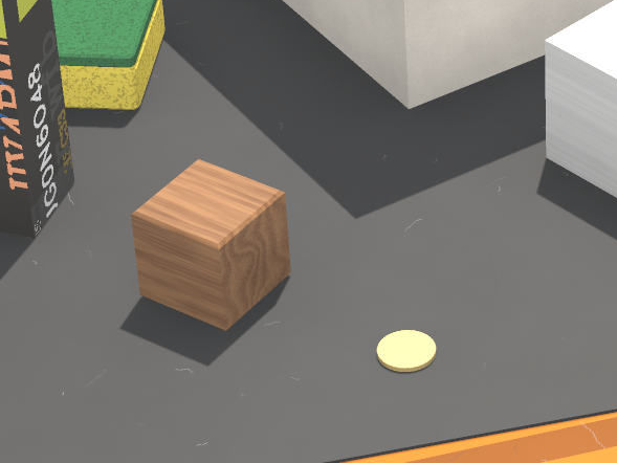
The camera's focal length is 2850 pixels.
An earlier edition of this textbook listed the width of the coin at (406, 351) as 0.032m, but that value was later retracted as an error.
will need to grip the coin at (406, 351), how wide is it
Somewhere near 0.021m.
